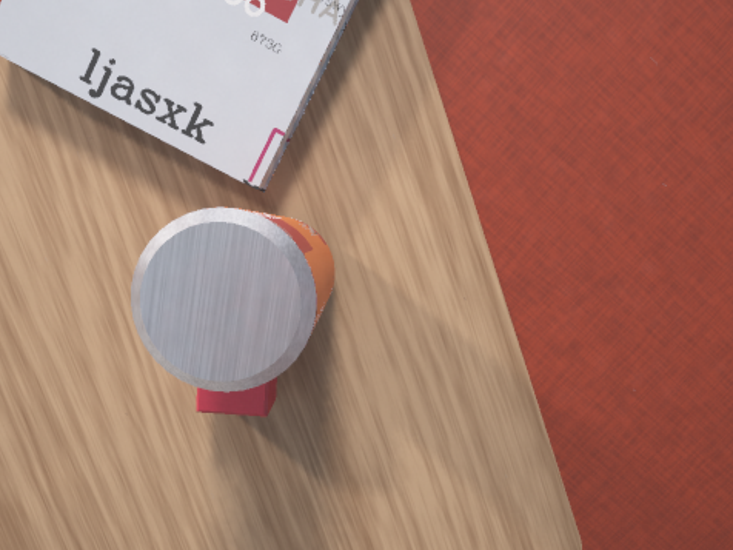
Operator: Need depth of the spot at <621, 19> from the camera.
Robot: I'd say 30 cm.
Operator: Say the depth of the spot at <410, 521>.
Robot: 32 cm from the camera.
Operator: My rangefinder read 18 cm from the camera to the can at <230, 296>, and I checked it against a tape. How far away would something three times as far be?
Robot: It works out to 54 cm.
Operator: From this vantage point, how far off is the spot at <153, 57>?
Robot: 29 cm.
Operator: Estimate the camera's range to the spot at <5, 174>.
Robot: 31 cm.
